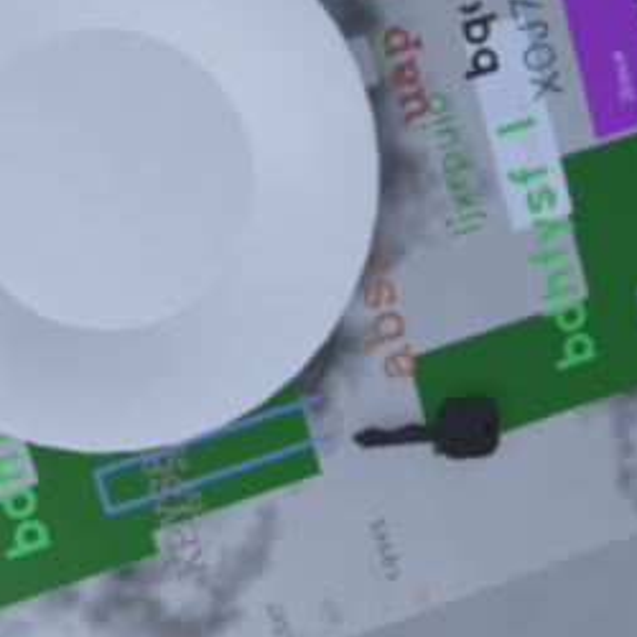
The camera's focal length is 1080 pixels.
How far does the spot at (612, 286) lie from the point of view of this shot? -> 38 cm.
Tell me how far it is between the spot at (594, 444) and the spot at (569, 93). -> 11.9 cm.
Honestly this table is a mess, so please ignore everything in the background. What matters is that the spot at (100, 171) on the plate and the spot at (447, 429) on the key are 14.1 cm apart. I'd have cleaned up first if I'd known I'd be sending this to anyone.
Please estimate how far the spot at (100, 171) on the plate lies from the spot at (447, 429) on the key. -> 14.1 cm.
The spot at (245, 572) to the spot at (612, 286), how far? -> 15.6 cm.
